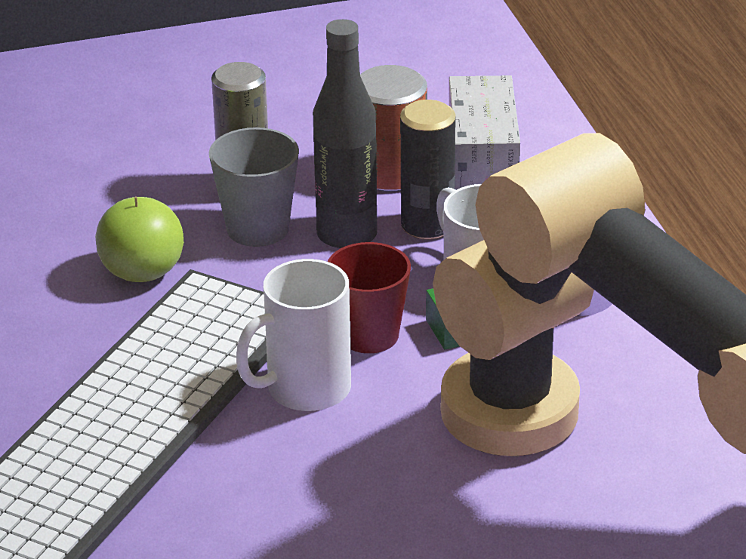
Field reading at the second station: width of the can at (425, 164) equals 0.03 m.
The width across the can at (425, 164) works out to 0.03 m.
